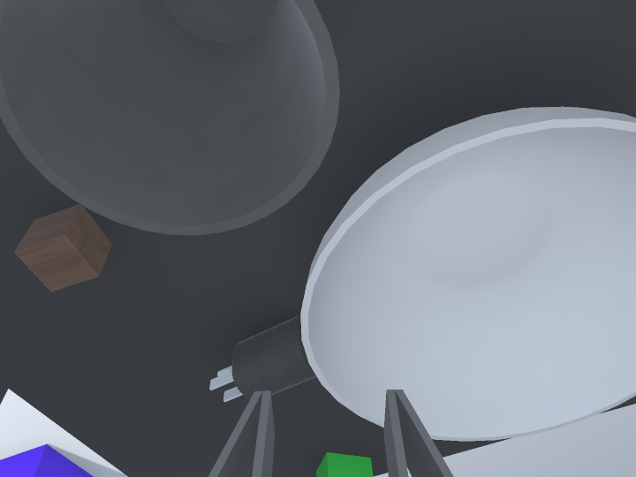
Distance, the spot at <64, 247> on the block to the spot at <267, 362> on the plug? 0.113 m
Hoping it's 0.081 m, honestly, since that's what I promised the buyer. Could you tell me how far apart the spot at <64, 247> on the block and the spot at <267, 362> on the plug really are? 0.113 m
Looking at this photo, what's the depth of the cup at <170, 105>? 0.169 m
